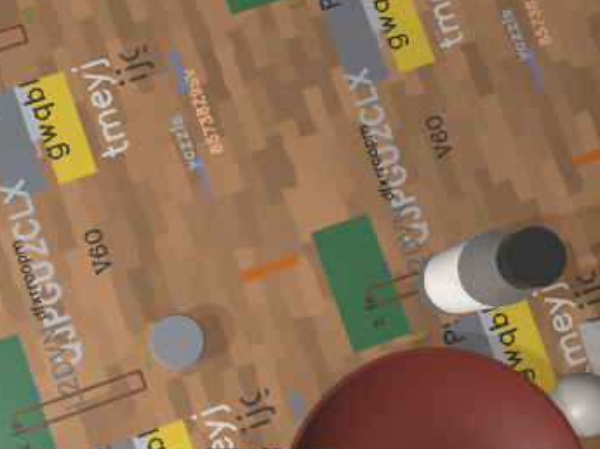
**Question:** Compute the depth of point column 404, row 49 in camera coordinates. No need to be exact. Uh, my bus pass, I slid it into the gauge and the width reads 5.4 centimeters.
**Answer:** The depth at point column 404, row 49 is 53 centimeters.

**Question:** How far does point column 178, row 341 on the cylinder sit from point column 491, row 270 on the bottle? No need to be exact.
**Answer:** Measured point to point, point column 491, row 270 on the bottle and point column 178, row 341 on the cylinder are 18 centimeters apart.

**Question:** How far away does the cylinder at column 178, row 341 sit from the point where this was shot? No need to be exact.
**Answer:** The distance from the camera to the cylinder at column 178, row 341 is 44 centimeters.

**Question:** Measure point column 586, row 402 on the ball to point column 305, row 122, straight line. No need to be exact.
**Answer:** Going straight from point column 586, row 402 on the ball to point column 305, row 122 covers 25 centimeters.

